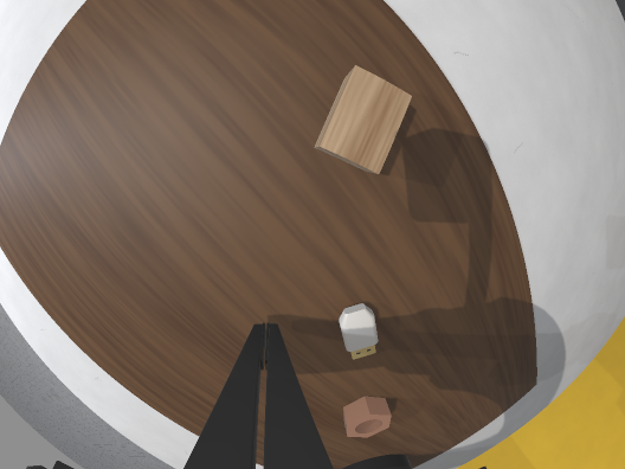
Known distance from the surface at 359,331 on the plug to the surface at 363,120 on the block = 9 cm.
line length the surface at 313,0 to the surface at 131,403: 27 cm
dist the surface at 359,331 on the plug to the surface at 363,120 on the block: 9 cm
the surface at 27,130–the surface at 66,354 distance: 16 cm
